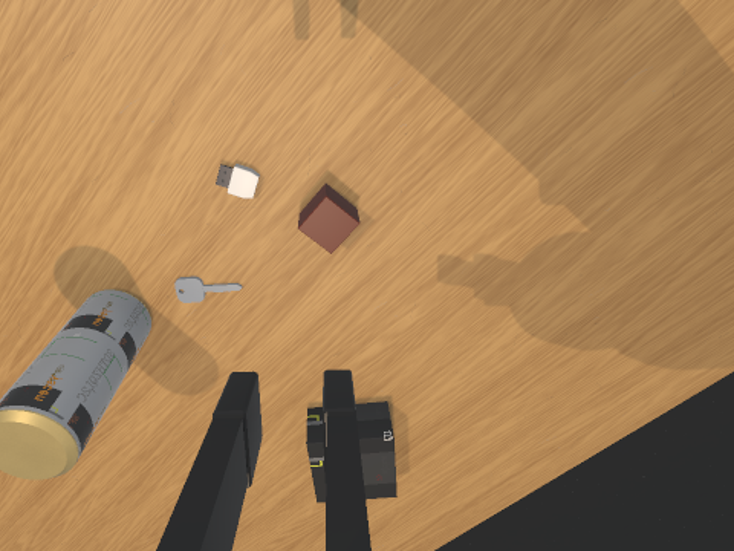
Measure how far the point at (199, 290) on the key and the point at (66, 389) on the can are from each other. I'd say 4.6 inches.
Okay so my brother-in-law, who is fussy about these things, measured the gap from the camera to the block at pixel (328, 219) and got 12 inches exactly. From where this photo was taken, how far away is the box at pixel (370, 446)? It's 15.4 inches away.
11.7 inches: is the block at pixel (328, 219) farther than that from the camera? yes
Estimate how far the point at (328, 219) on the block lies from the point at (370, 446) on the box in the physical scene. I get 8 inches.
